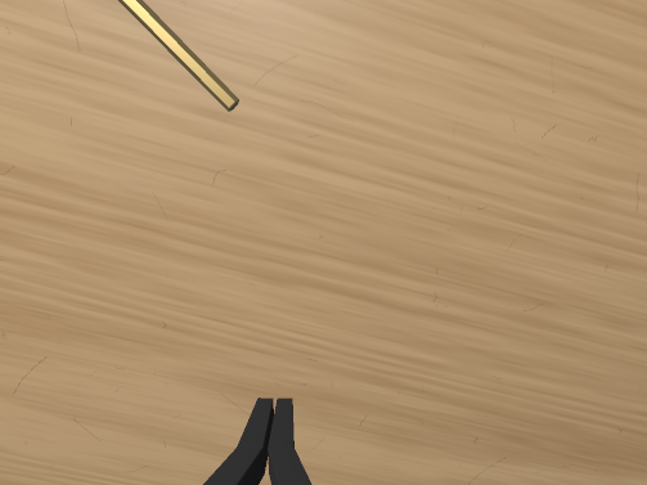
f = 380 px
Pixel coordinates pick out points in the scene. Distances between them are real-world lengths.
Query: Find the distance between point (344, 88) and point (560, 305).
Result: 13 centimeters
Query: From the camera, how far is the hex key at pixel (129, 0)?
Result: 13.1 centimeters
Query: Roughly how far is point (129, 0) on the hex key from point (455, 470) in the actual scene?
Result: 24.3 centimeters
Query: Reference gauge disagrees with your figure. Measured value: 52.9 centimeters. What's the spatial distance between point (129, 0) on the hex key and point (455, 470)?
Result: 52.9 centimeters
